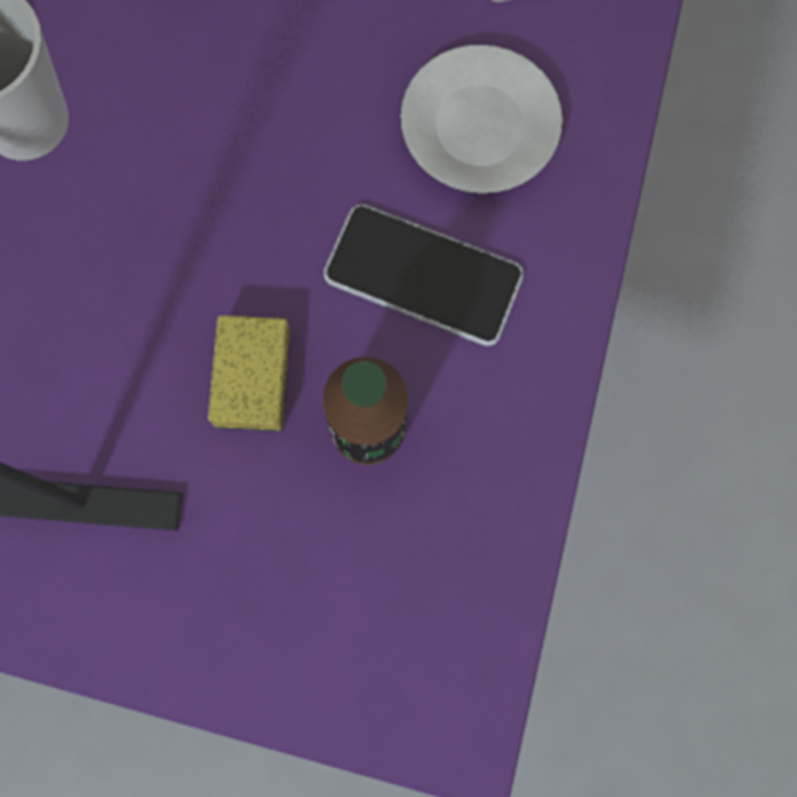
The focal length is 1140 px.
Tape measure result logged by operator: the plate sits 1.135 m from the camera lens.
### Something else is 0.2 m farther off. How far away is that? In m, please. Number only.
1.335

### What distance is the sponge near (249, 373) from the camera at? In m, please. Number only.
1.026

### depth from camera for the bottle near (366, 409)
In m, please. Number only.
0.878

